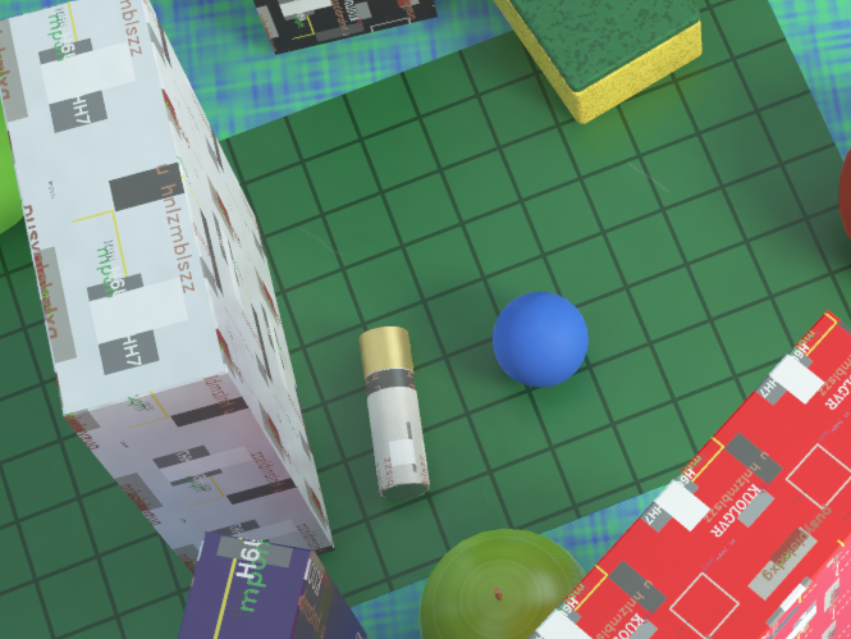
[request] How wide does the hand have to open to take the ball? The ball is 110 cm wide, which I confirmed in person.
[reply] I think there's been a mix-up: it looks like 3.9 cm, not 110 cm.
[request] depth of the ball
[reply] Maybe 103.1 cm.
